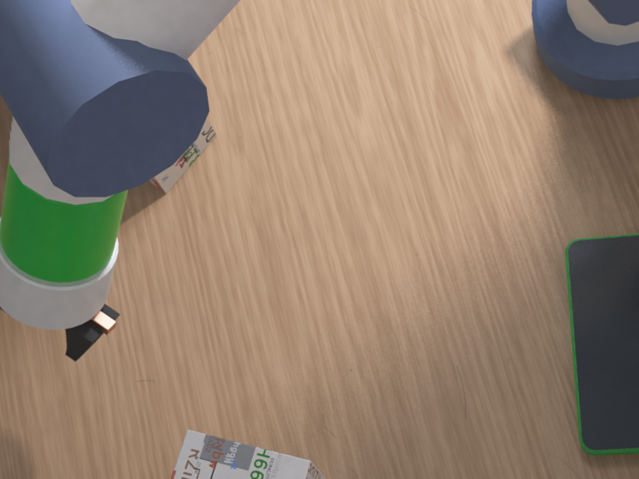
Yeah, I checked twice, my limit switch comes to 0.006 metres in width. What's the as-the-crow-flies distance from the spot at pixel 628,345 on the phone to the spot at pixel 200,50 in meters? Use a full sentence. A straight line from the spot at pixel 628,345 on the phone to the spot at pixel 200,50 would be 0.407 metres long.
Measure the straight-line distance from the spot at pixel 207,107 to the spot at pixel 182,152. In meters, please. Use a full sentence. In the real scene, the spot at pixel 207,107 and the spot at pixel 182,152 are separated by 0.034 metres, point to point.
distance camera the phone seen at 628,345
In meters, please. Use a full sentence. The camera is separated from the phone seen at 628,345 by 0.954 metres.
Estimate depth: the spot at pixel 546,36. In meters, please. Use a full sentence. The distance between the lens and the spot at pixel 546,36 is 1.028 metres.
